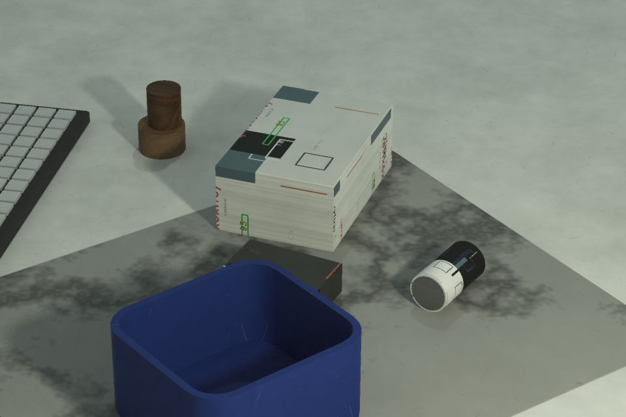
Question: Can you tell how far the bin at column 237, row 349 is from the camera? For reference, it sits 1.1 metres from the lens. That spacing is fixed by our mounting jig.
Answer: 1.1 metres

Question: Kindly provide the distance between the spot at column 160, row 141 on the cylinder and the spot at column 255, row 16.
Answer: About 0.24 metres

